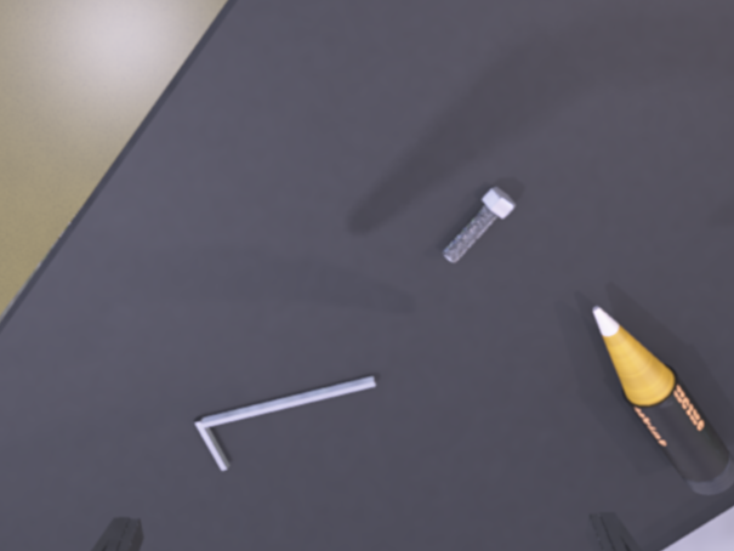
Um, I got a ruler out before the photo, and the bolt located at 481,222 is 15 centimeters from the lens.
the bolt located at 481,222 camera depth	15 centimeters
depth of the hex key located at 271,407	18 centimeters
